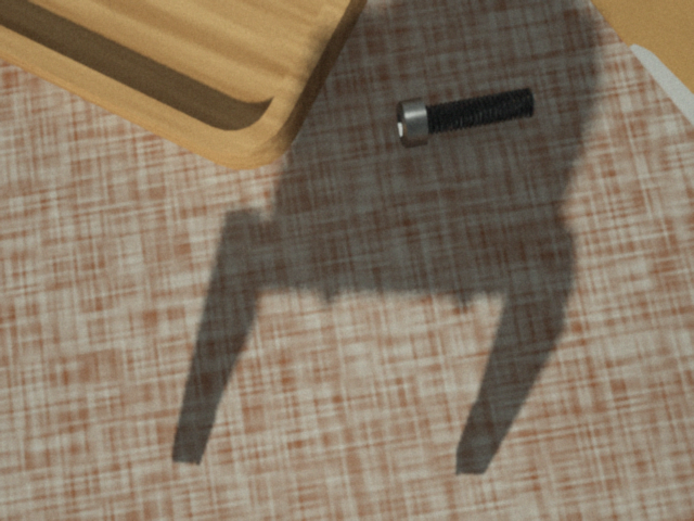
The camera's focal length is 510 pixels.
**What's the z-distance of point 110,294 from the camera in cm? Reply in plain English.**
The distance from the camera to point 110,294 is 13.8 cm.

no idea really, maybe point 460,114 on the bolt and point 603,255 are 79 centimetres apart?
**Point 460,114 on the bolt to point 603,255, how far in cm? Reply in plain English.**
Going straight from point 460,114 on the bolt to point 603,255 covers 5.3 cm.

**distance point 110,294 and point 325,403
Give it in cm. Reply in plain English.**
In the real scene, point 110,294 and point 325,403 are separated by 6.5 cm, point to point.

